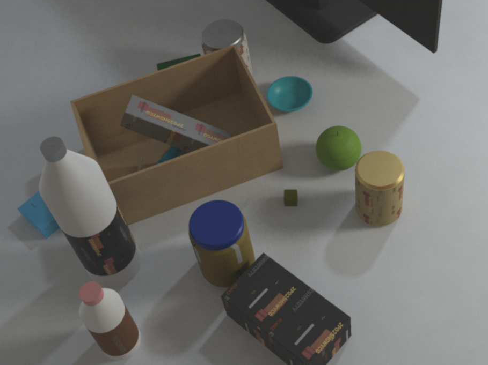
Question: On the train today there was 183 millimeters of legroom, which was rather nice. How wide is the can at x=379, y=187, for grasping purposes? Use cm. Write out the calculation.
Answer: Depth ≈ 113.0 cm
Edges: (355, 188), (403, 188)
Span in the image = 403 - 355 = 48 px
Focal length ≈ 750 px
Actual span = depth * span in the image / focal length = 113.0 * 48 / 750 = 7.2 cm
